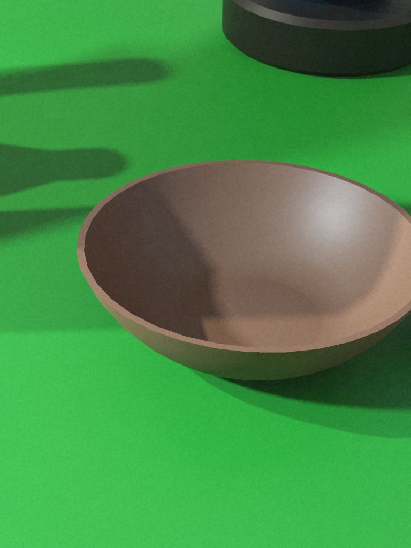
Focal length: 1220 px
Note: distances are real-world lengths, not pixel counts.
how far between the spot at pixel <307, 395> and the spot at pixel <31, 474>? 11.2 cm
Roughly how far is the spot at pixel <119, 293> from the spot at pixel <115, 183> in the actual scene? 12.4 cm
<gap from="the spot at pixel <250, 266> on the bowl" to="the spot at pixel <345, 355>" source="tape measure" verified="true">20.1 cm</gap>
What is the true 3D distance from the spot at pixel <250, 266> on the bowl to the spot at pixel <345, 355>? 20.1 cm
